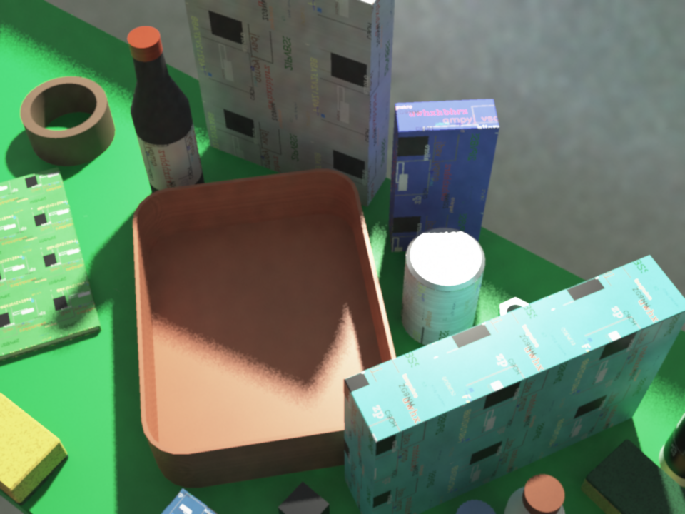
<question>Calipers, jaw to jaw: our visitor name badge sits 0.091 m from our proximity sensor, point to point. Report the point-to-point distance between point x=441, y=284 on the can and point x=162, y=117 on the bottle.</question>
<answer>approximately 0.322 m</answer>
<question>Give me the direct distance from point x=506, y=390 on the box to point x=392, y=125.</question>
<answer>approximately 0.699 m</answer>
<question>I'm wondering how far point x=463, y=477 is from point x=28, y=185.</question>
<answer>approximately 0.588 m</answer>
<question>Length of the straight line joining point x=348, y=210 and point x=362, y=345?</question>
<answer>approximately 0.157 m</answer>
